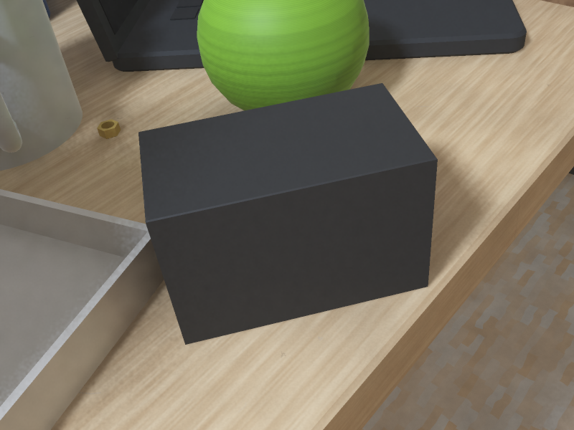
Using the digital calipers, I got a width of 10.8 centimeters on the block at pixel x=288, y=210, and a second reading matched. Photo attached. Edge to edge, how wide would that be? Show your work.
Actual size: about 10.8 cm, as given
No estimate is needed, so the answer is 10.8 cm.
